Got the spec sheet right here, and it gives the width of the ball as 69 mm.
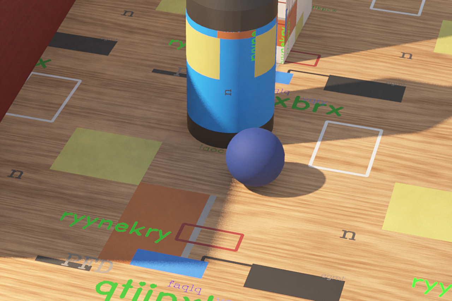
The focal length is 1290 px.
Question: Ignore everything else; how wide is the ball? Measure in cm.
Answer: 6.9

